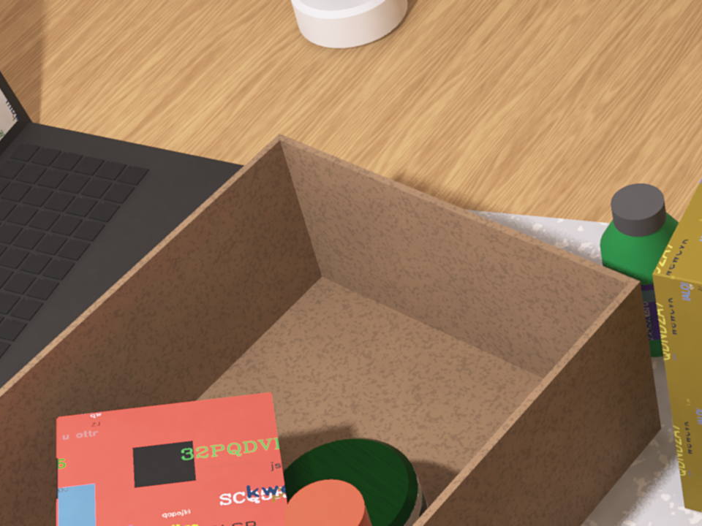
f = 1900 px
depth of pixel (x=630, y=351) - 39.9 inches
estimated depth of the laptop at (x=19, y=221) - 51.5 inches
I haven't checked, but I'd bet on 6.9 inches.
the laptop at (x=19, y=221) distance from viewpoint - 51.5 inches
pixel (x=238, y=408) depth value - 40.8 inches
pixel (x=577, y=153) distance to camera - 49.6 inches
